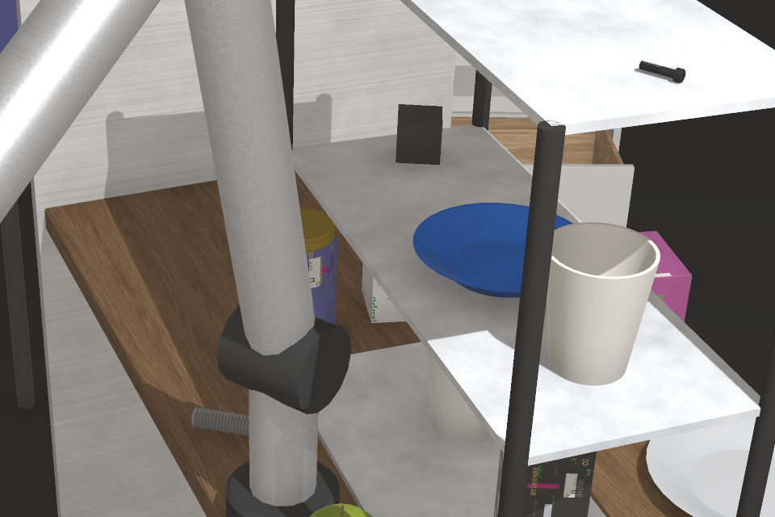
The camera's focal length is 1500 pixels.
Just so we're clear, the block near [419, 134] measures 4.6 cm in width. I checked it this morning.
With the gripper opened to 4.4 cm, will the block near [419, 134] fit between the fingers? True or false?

False.

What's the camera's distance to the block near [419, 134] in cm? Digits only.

158.7

